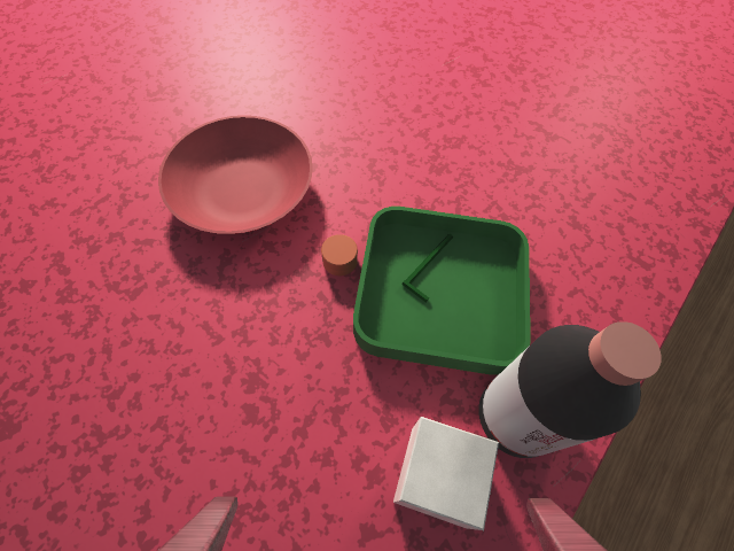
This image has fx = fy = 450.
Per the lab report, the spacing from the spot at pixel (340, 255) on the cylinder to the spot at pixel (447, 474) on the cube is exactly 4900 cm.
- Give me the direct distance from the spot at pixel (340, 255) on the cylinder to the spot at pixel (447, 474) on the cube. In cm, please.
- That 4900 cm doesn't fit this picture. I'd estimate 21 cm.
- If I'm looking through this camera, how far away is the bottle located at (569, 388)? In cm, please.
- 25 cm
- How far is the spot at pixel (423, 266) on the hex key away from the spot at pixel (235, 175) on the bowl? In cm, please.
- 22.8 cm
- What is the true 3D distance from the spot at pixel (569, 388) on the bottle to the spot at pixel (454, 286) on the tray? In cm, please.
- 19.1 cm
